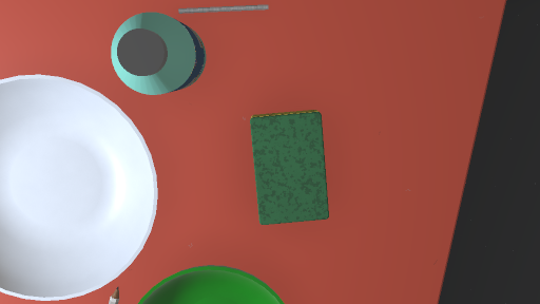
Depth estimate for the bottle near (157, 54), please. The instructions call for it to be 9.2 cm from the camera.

38.1 cm.

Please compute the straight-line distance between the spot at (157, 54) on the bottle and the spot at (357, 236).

25.2 cm.

